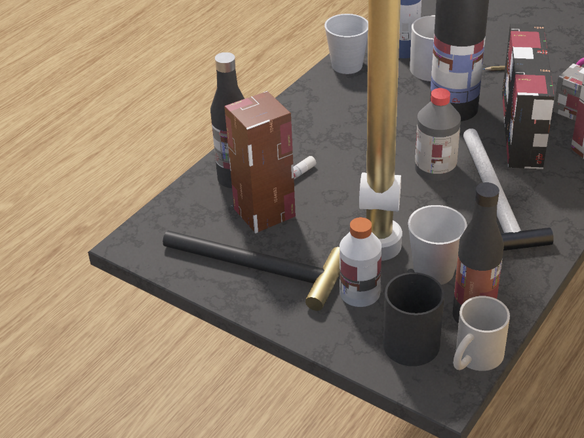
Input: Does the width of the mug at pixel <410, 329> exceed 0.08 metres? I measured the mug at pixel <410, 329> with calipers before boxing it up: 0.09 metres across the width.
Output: yes
